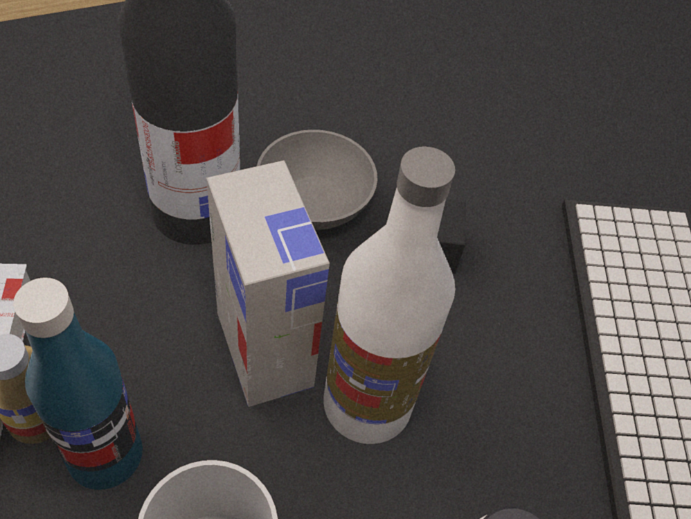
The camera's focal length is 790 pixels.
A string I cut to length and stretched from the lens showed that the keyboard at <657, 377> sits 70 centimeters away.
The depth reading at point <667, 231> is 80 centimeters.
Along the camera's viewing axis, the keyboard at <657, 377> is 70 centimeters out.
